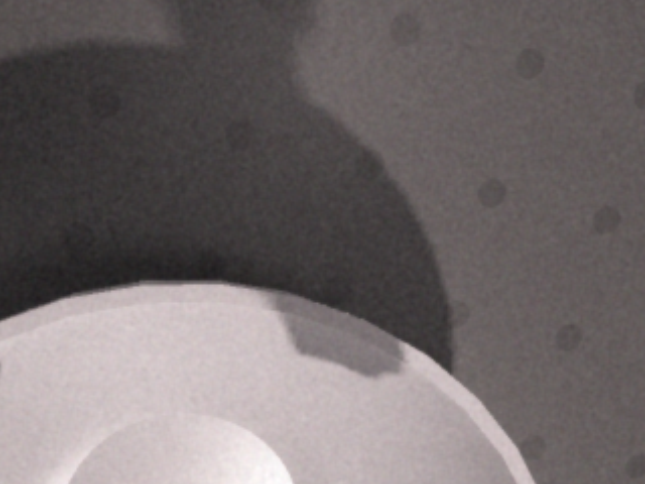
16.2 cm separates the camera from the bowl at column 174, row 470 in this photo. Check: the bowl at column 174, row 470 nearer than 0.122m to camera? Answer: no
